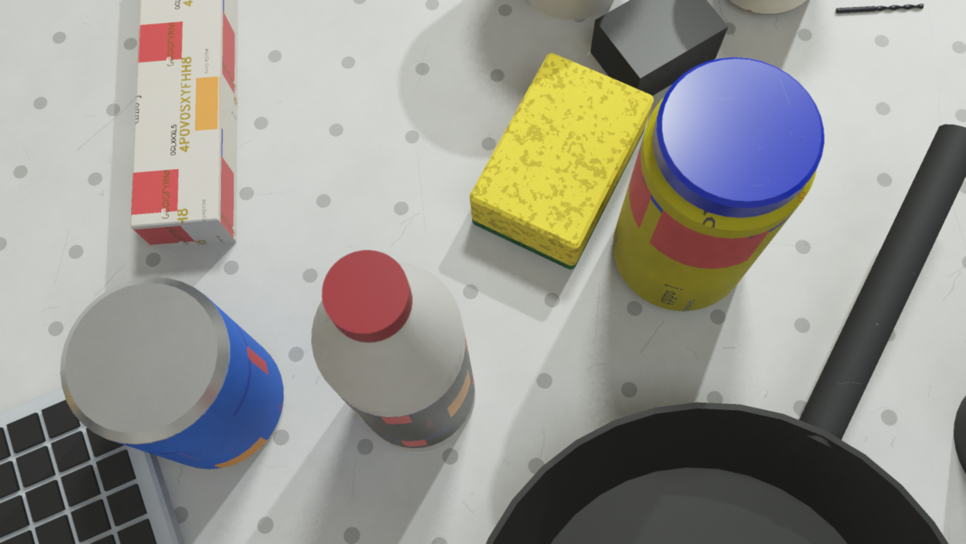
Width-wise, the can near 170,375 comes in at 7.2 centimetres.
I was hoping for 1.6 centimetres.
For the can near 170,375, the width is 7.2 centimetres.
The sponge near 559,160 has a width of 6.7 centimetres.
